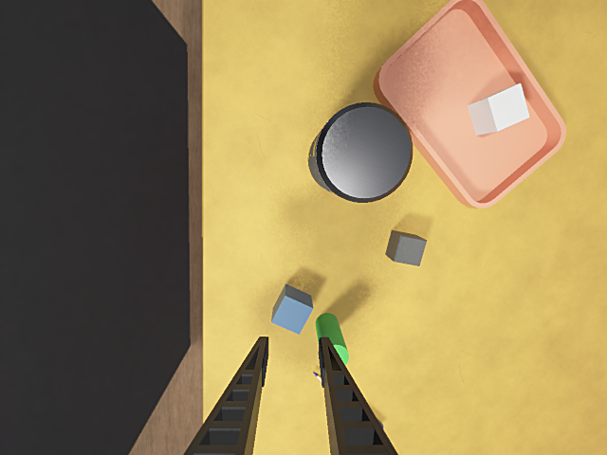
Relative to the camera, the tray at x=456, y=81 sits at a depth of 312 mm.
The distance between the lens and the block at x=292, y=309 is 319 mm.
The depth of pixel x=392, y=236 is 336 mm.
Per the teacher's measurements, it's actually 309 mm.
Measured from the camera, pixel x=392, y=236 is 309 mm away.
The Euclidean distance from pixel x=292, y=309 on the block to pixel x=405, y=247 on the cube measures 128 mm.
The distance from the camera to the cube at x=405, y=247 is 291 mm.
